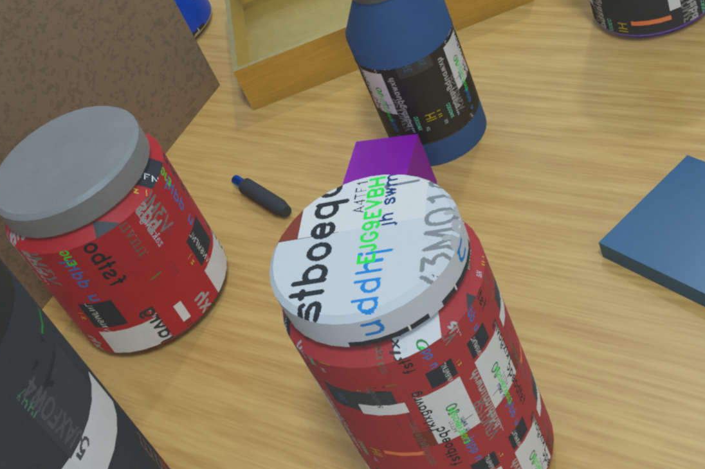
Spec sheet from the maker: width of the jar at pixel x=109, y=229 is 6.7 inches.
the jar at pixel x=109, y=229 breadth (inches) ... 6.7
